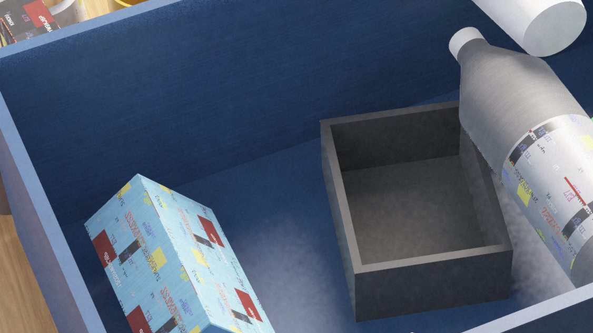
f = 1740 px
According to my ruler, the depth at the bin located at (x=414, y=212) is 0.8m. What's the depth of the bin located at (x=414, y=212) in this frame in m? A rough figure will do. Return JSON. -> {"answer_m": 0.8}
